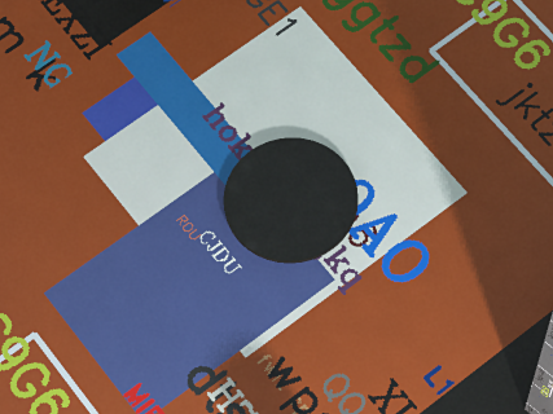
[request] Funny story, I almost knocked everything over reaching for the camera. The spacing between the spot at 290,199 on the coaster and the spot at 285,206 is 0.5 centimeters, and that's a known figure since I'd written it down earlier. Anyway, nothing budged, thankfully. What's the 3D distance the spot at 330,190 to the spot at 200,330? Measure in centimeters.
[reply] 11.2
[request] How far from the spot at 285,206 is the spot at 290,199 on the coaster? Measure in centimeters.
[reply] 0.5
